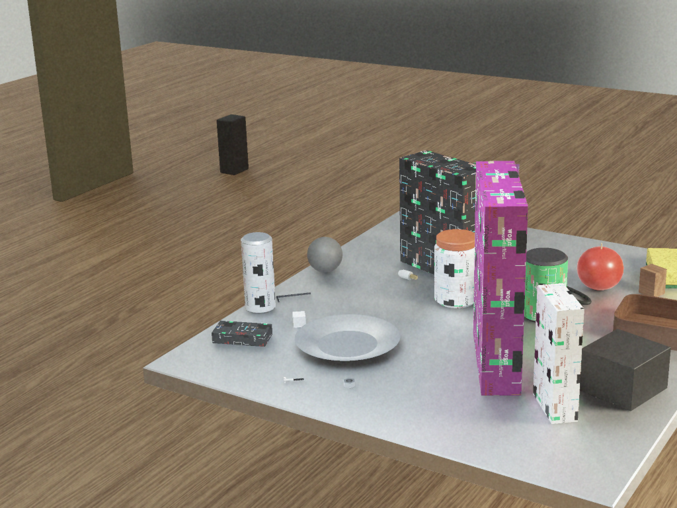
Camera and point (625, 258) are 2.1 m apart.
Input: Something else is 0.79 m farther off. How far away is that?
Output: 2.89 m
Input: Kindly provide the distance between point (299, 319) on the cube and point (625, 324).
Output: 0.52 m
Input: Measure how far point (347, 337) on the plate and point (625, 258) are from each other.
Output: 0.61 m
